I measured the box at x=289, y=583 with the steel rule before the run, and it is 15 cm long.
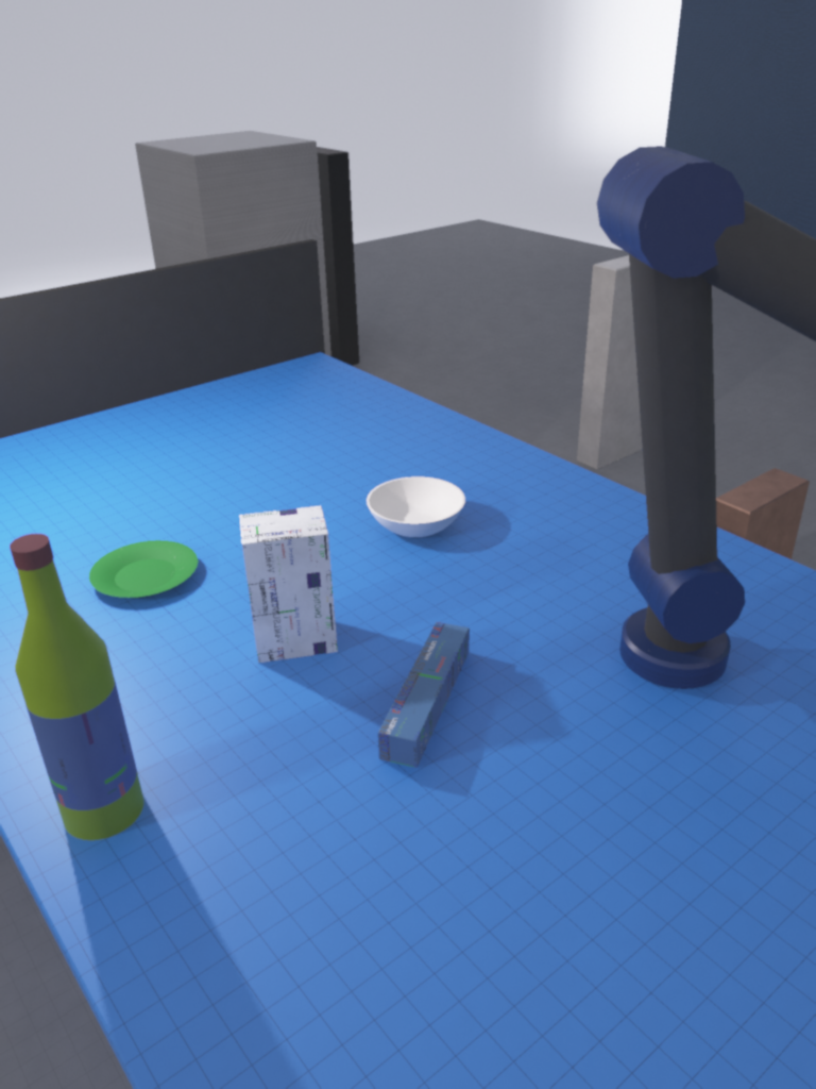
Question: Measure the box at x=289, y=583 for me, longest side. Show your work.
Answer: True size ≈ 15.0 cm (from the question)
So the length is 15.0 cm.
